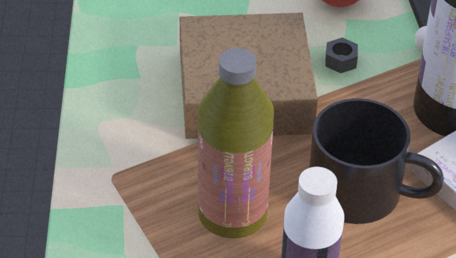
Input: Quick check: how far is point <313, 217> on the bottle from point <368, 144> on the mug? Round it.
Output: About 0.2 meters.
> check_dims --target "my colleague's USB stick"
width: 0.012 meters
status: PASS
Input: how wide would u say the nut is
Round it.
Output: Just about 0.03 meters.
